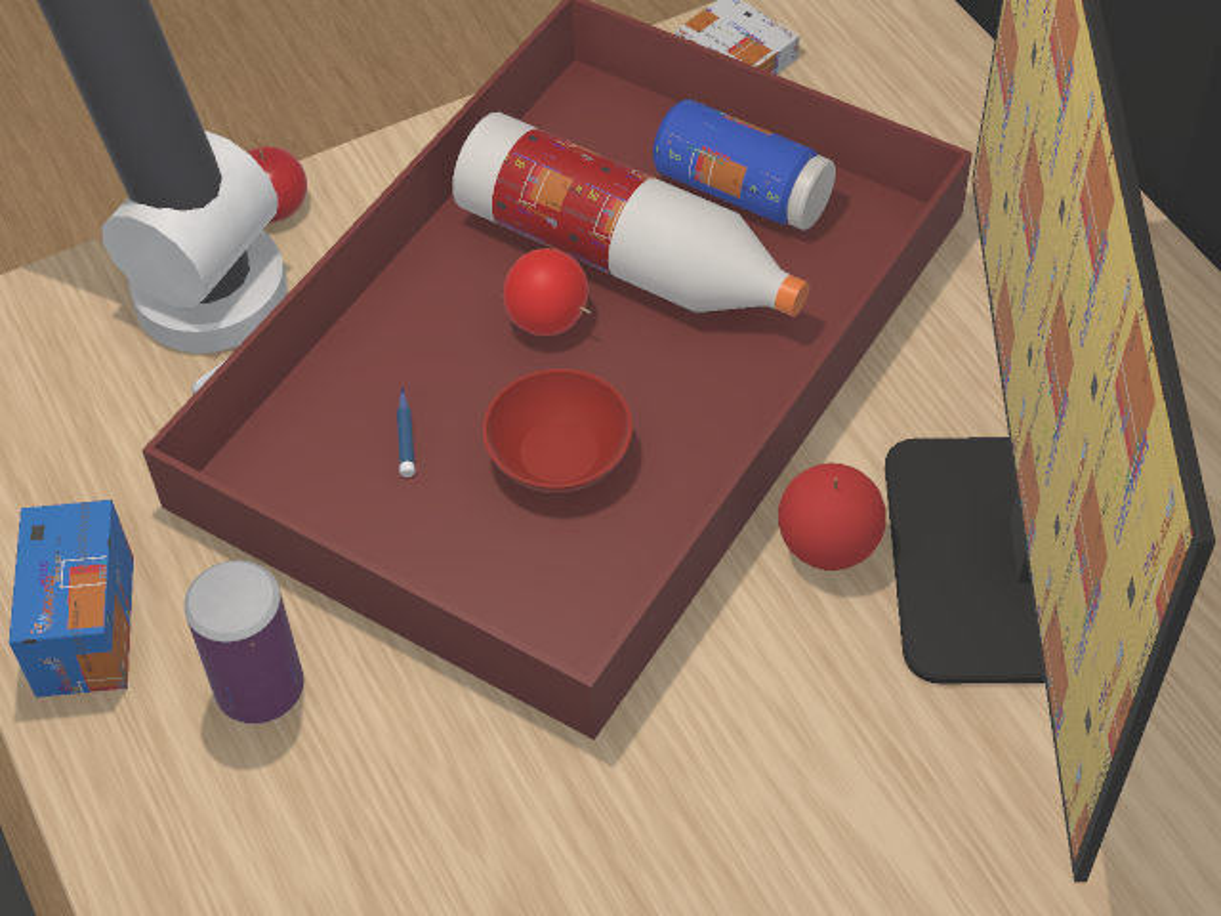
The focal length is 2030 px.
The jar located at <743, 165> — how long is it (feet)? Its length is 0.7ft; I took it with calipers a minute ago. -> 0.7
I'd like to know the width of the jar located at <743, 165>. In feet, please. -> 0.3
